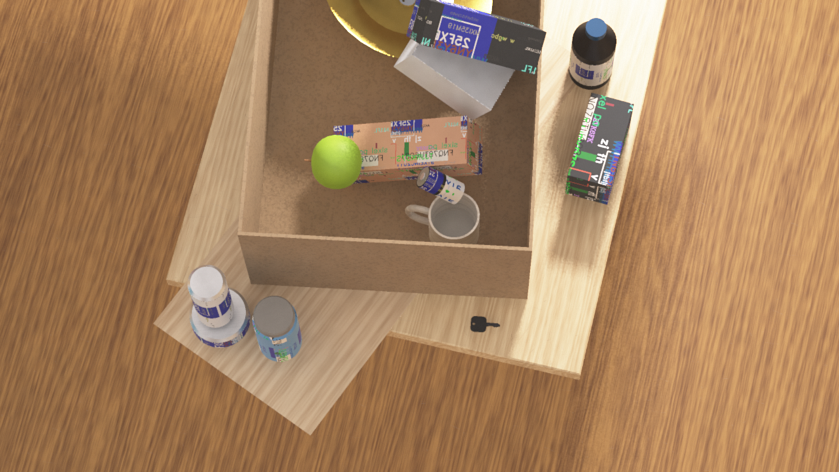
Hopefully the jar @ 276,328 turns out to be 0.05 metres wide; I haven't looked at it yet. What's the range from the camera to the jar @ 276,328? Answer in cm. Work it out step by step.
Physical size: about 6.1 cm
Edges: (256, 333), (298, 323)
Size in the image = sqrt((298 - 256)^2 + (333 - 323)^2) = 43 px
Focal length: about 2340 px
Depth = focal length * physical size / size in the image = 2340 * 6.1 / 43 = 332.0 cm
